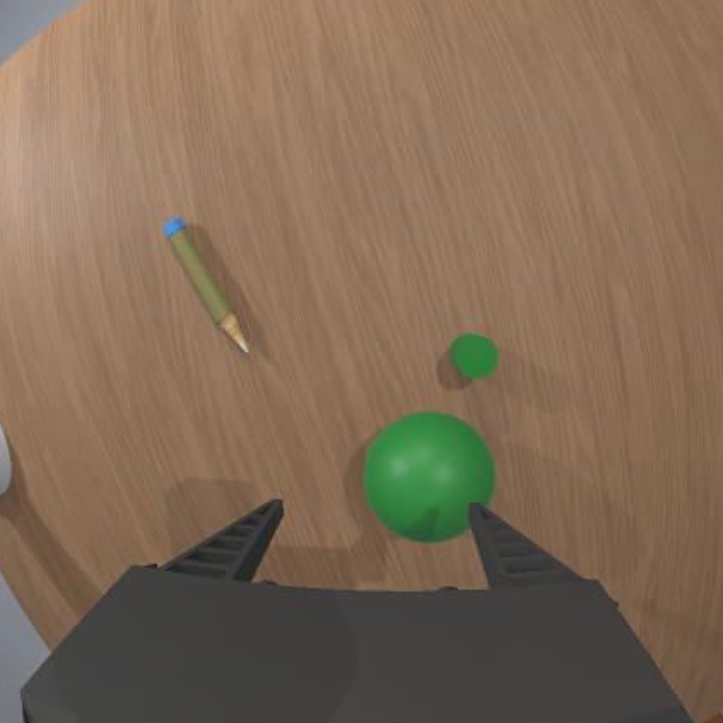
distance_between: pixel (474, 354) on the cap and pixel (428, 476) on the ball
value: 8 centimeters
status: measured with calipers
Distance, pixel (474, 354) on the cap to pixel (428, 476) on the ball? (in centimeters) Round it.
8 centimeters
